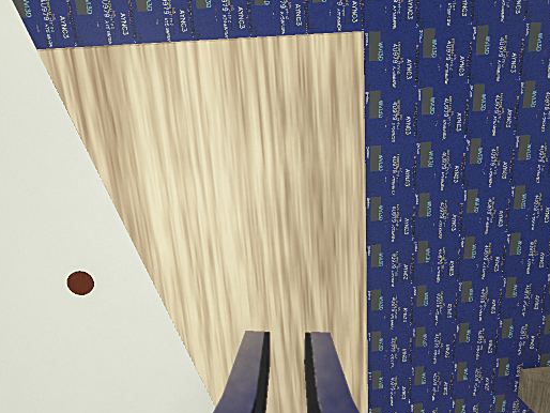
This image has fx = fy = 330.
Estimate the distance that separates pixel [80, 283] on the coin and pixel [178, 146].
15 cm
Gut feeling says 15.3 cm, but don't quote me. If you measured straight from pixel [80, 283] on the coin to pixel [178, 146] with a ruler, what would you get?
15 cm
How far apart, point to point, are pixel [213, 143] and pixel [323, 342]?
21.7 cm
